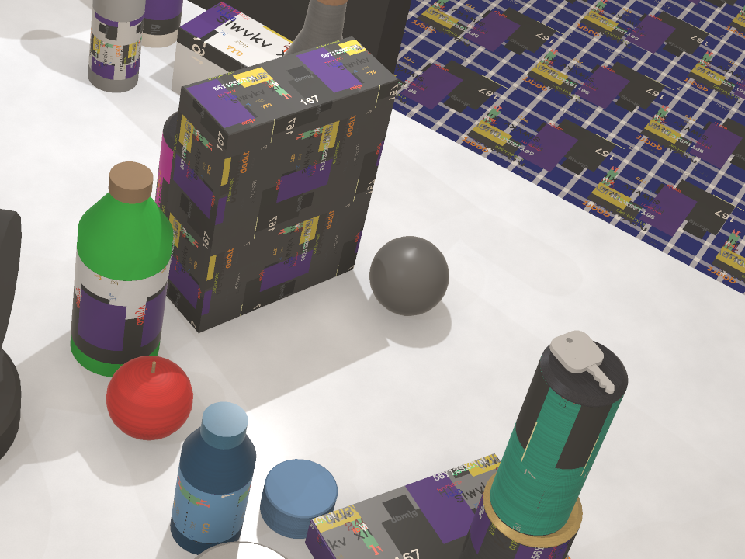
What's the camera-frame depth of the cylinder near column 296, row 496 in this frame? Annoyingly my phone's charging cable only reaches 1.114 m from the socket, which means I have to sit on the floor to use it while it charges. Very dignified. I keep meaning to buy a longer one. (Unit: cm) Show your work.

Real size ≈ 5.2 cm
Opposite edges: (263, 490), (334, 507)
Apparent size = sqrt((334 - 263)^2 + (507 - 490)^2) = 73 px
Focal length ≈ 1500 px
Distance = focal length * real size / apparent size = 1500 * 5.2 / 73 = 106.8 cm
